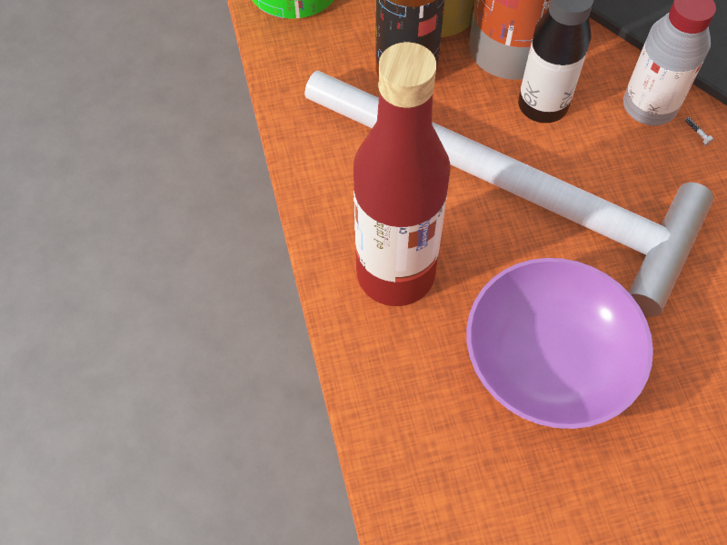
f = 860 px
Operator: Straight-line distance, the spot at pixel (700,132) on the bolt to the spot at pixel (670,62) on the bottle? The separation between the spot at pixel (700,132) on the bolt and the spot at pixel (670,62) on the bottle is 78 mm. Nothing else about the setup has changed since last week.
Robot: 78 mm
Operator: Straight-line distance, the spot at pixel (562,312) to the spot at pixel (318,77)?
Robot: Approximately 260 mm
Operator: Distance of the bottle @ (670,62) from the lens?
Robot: Approximately 617 mm
